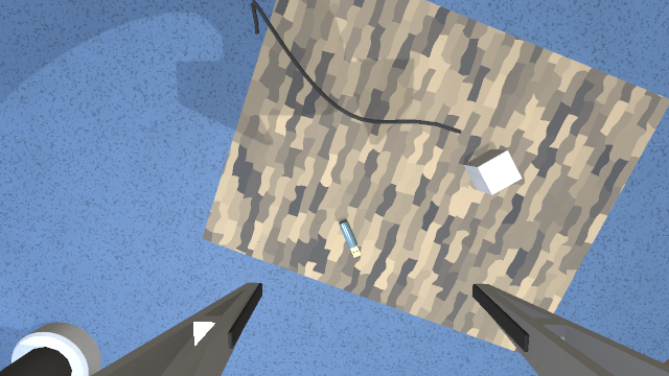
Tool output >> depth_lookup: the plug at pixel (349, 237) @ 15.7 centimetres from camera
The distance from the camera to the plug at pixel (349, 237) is 15.7 centimetres.
